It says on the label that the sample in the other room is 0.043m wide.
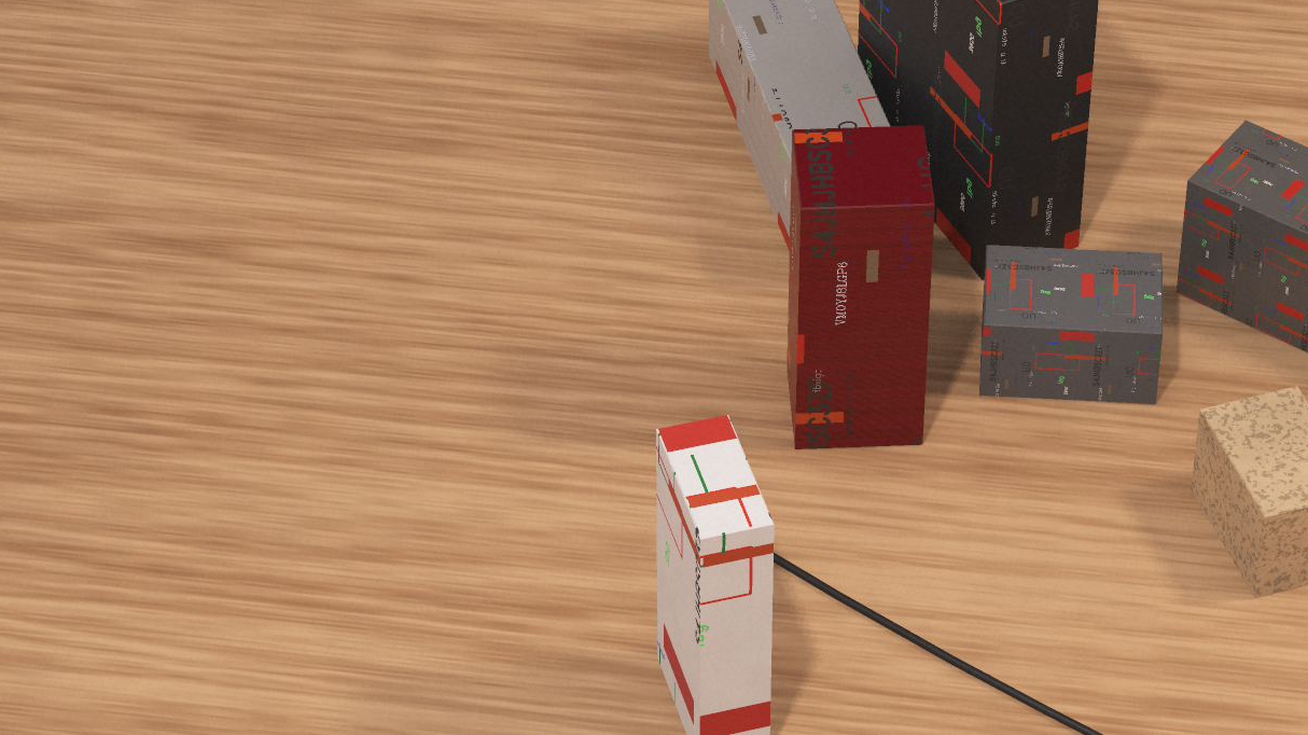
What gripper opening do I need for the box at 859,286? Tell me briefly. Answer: 0.08m
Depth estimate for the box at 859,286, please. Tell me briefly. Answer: I'd say 2.43m.
